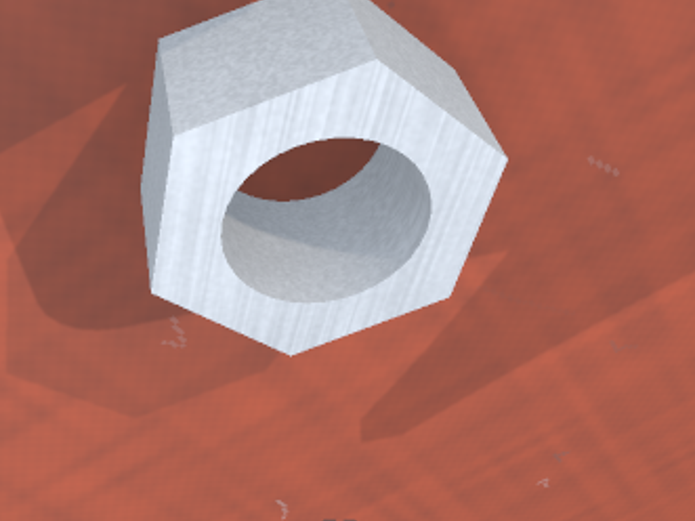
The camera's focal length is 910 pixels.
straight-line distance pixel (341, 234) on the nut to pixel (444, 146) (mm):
21
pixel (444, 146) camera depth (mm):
85
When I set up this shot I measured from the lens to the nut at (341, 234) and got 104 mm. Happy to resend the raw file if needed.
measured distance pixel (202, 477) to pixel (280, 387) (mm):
23
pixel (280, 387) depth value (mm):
132
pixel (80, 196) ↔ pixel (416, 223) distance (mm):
38
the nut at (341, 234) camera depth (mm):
104
